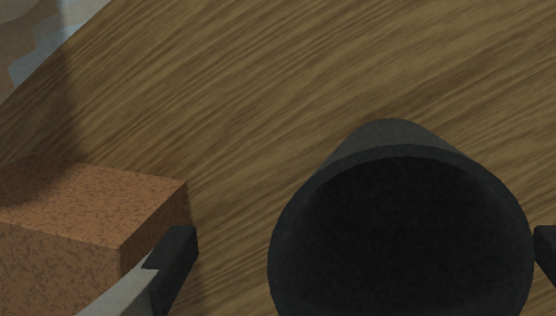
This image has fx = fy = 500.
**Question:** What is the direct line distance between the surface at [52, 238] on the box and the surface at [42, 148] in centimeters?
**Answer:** I'd say 8.5 cm.

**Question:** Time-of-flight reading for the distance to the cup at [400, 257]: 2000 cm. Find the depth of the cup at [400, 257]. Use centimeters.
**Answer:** That 2000 cm doesn't fit this picture. I'd estimate 18.7 cm.

